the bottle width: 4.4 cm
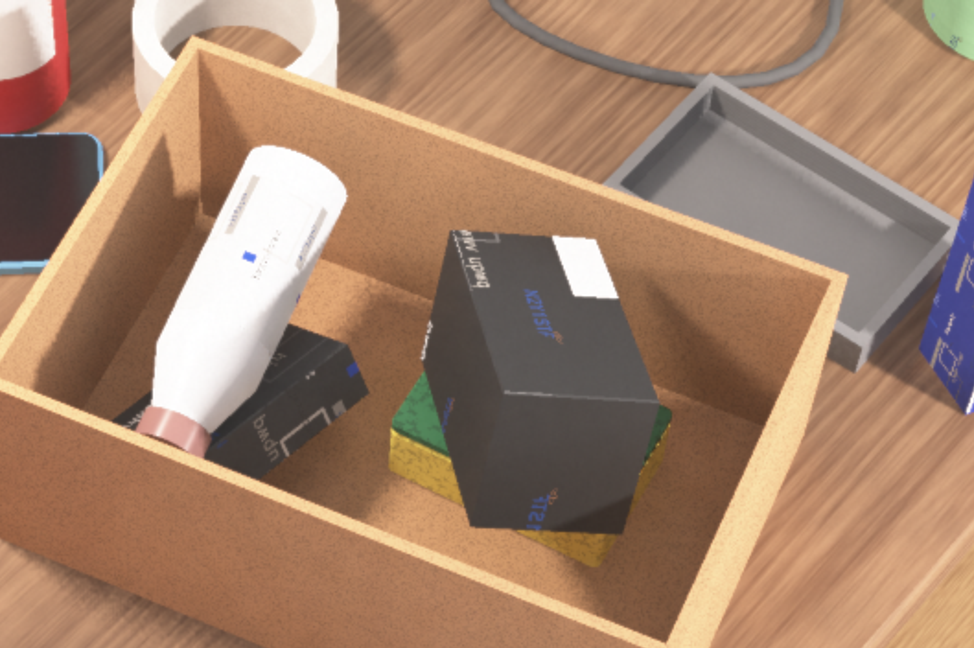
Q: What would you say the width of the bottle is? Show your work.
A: Physical size = 4.4 cm (your figure)
No estimate is needed, so the answer is 4.4 cm.
